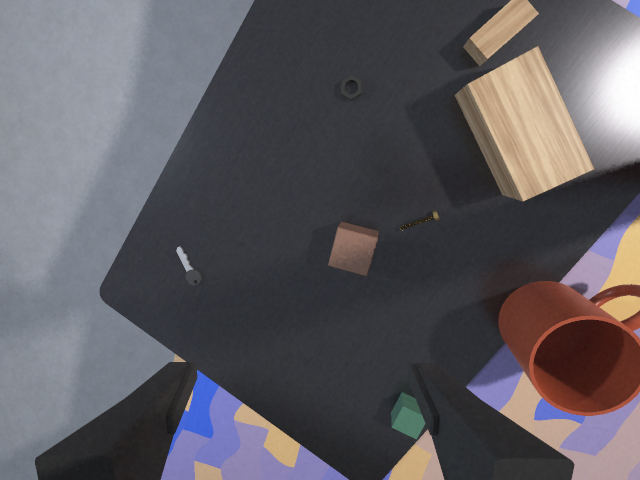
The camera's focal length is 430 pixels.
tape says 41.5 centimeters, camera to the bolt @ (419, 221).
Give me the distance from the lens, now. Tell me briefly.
The depth of the bolt @ (419, 221) is 41.5 centimeters.
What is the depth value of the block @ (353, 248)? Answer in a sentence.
Relative to the camera, the block @ (353, 248) sits at a depth of 39.7 centimeters.
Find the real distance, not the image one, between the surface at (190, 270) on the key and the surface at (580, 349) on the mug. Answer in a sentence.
The surface at (190, 270) on the key and the surface at (580, 349) on the mug are 38.8 centimeters apart.
